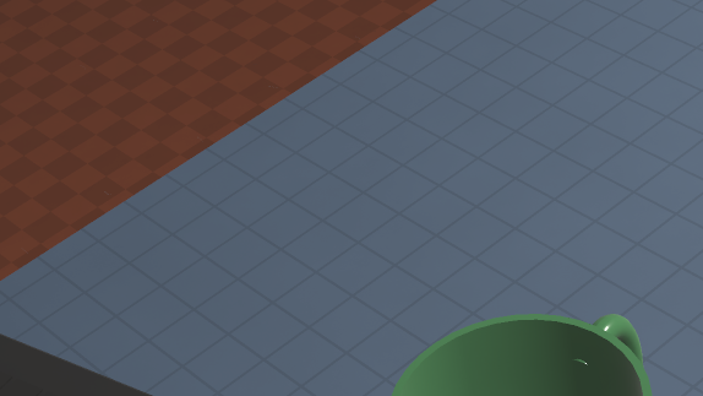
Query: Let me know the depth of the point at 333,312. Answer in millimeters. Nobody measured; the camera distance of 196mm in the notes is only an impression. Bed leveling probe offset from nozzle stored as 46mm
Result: About 827mm from the camera.
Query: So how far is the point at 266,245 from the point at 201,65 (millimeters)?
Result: 1608mm or so.
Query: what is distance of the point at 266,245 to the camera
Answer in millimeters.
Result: Approximately 873mm.
